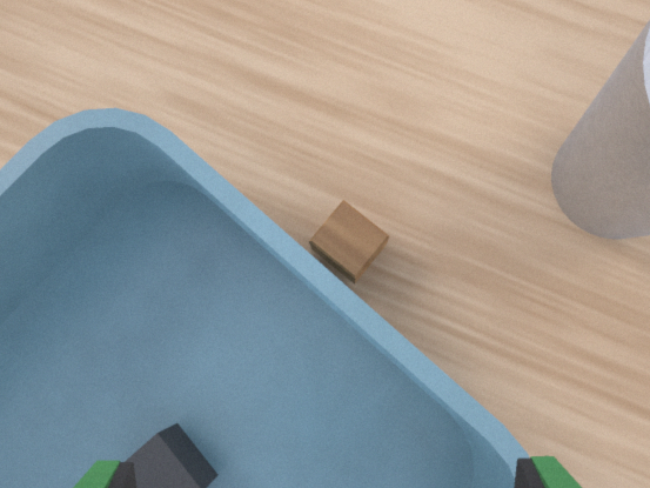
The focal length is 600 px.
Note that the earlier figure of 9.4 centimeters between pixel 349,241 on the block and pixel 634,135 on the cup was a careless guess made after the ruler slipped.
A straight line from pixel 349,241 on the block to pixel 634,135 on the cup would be 10.4 centimeters long.
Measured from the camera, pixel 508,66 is 26.2 centimeters away.
